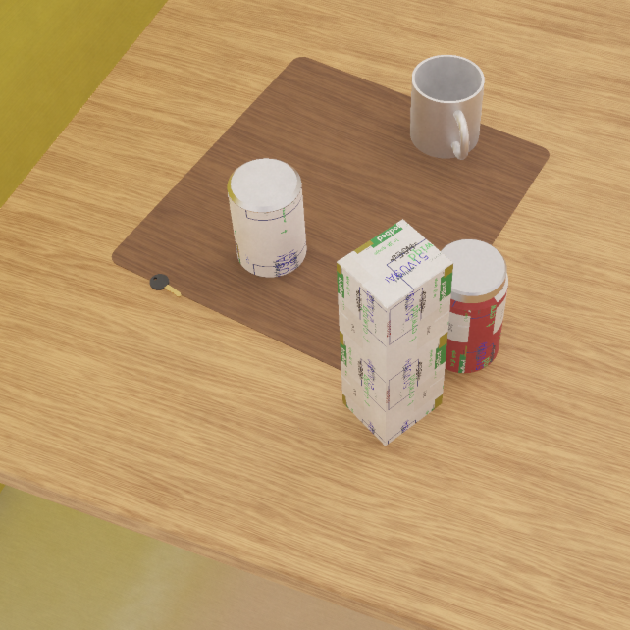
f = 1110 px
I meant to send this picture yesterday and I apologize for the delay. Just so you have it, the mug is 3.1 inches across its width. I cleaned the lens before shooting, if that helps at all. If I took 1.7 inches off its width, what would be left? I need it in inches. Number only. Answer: 1.4
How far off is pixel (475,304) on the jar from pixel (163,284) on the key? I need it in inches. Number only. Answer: 13.9
